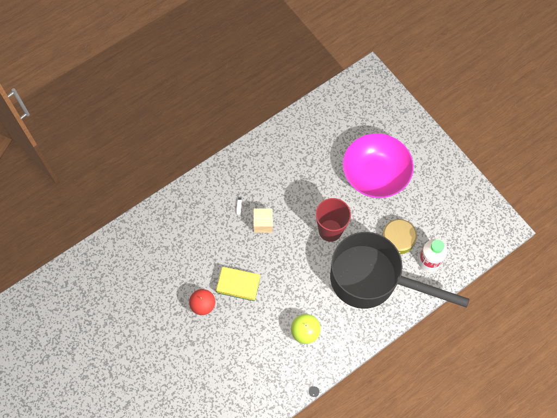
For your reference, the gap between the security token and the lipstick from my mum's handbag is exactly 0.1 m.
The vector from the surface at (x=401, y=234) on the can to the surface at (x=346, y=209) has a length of 0.16 m.
